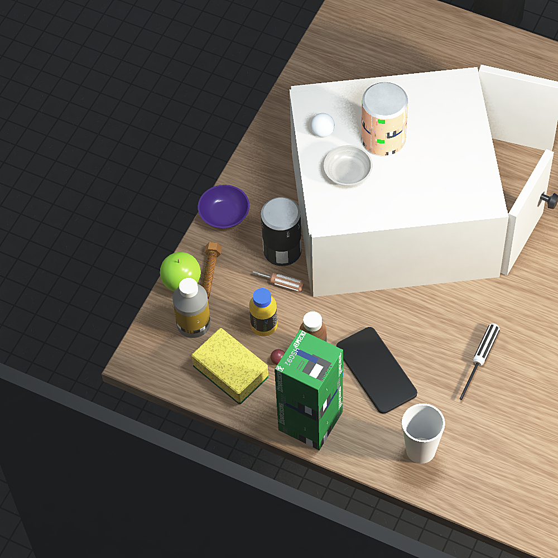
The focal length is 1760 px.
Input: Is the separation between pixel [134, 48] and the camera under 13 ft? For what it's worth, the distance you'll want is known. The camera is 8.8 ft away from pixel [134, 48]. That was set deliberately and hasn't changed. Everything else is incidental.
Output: Yes
